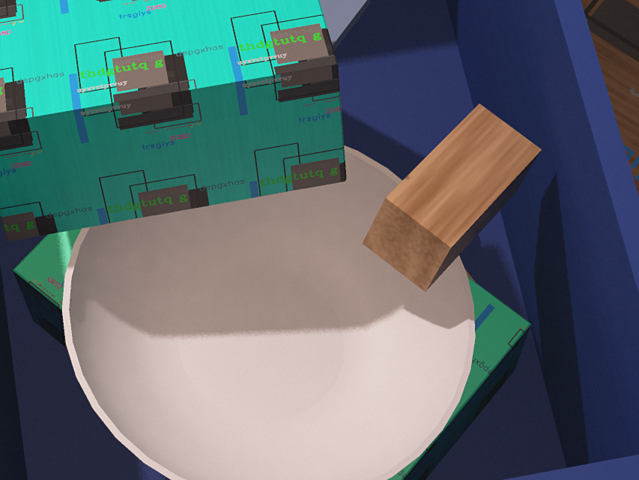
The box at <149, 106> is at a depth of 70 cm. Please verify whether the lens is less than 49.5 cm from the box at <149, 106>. nope
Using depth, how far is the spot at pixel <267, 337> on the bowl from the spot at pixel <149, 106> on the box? 14.1 cm
